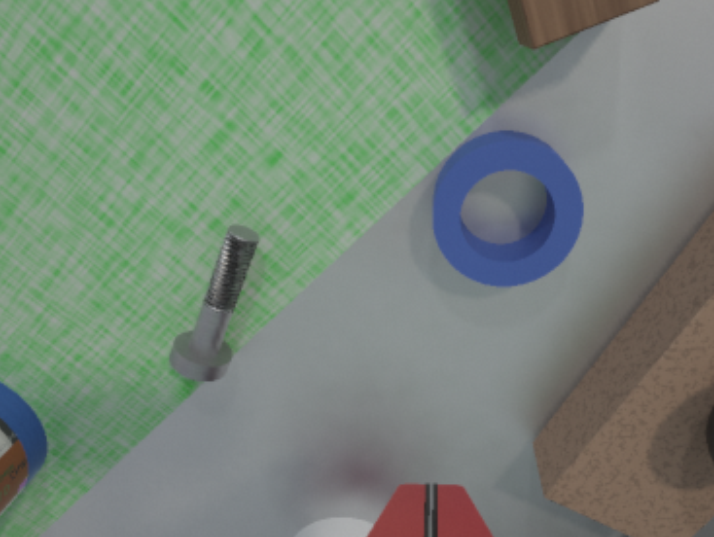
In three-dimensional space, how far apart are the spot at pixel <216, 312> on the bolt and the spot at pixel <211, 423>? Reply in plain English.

2.7 in or so.

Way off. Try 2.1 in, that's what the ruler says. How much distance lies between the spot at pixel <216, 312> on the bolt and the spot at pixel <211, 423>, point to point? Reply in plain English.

I get 2.1 in.

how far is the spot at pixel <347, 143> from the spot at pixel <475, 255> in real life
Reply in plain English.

Straight line: 1.9 in.

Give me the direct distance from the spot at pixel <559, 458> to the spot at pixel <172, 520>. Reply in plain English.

It comes to 5.9 in.

